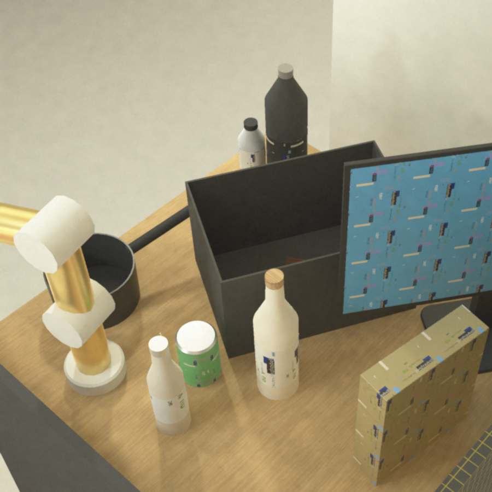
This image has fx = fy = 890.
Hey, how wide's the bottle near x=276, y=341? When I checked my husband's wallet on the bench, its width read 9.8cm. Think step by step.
Distance from the camera ≈ 148.9 cm
Edges: (254, 334), (298, 333)
Size in pixels = sqrt((298 - 254)^2 + (334 - 333)^2) = 44 px
True size = distance from the camera * size in pixels / focal length = 148.9 * 44 / 890 = 7.4 cm
